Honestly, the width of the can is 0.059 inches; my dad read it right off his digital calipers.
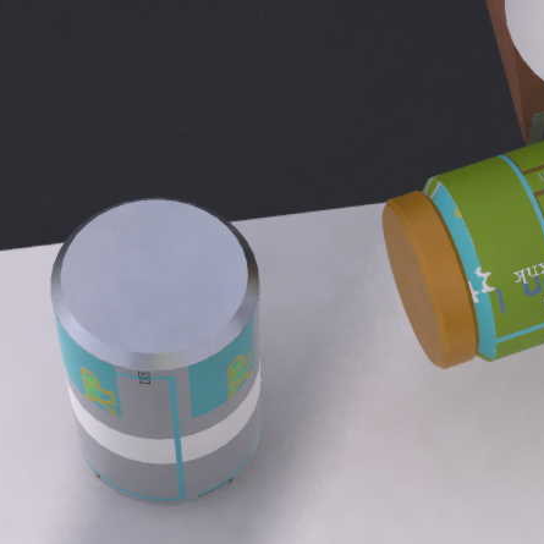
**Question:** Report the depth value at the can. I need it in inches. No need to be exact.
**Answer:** 25 inches

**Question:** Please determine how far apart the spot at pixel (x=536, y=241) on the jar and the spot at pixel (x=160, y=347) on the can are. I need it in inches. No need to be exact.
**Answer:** 6 inches

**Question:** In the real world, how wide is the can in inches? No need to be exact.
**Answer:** Roughly 3 inches. The 0.059 inches figure must have the wrong number or unit.

